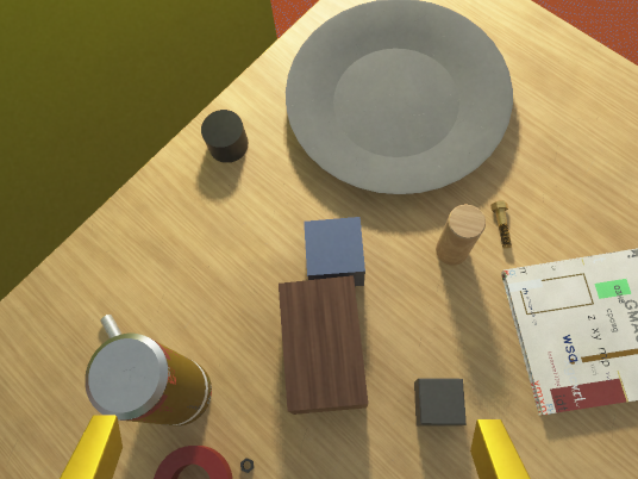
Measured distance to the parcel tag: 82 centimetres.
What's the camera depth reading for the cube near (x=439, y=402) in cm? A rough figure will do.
45
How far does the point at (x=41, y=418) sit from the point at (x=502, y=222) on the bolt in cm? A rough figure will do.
42
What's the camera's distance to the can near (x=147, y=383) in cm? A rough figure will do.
37
